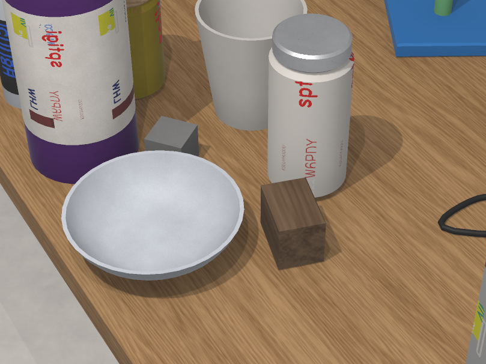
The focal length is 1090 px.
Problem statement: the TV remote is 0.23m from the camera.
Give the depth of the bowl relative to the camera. About 0.825m.
